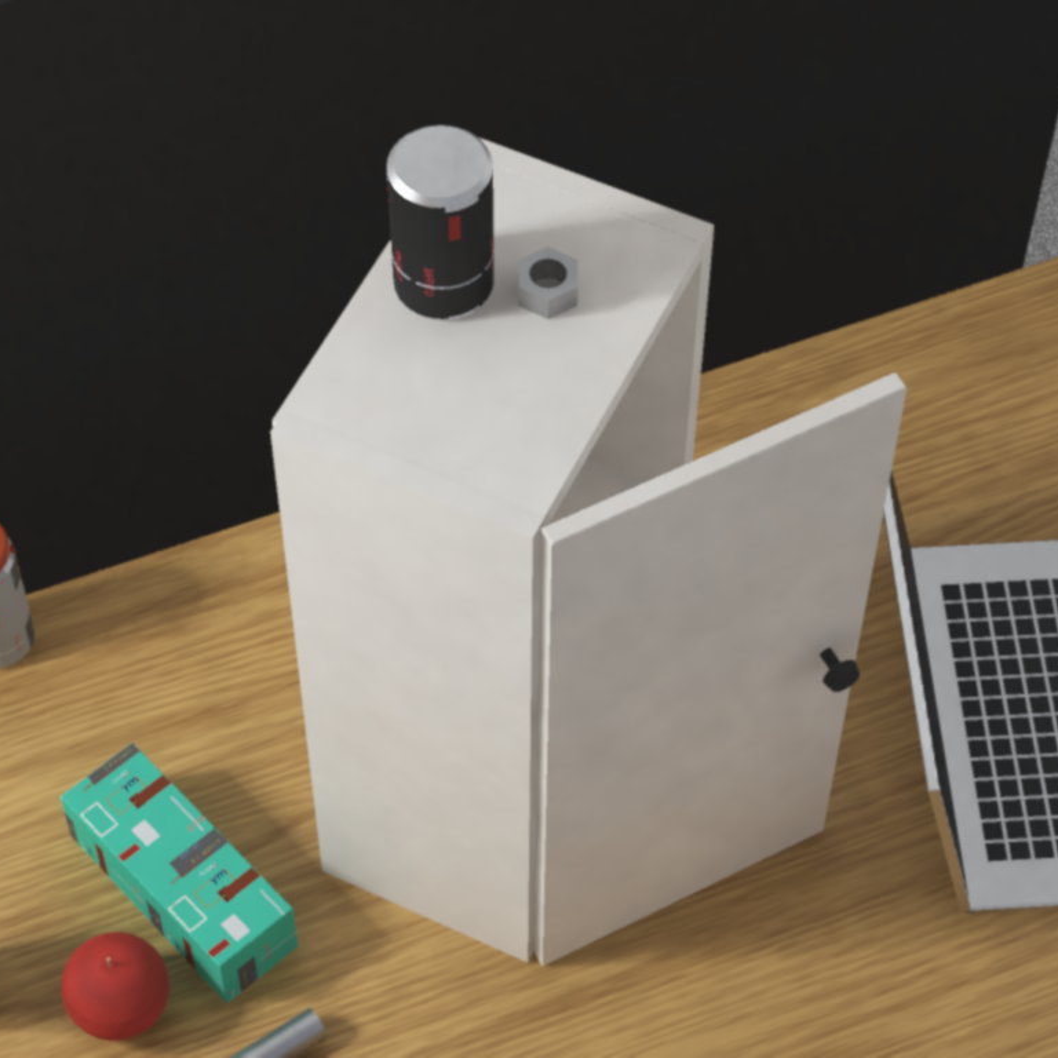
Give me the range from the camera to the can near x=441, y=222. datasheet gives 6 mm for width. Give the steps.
6 mm can't be right, so I'll go by the picture.
Real size ≈ 6.4 cm
Opposite edges: (389, 223), (491, 221)
Apparent size = √((491 − 389)² + (223 − 221)²) = 102 px
Focal length ≈ 2930 px
Depth = focal length × real size / apparent size = 2930 × 6.4 / 102 = 183.8 cm
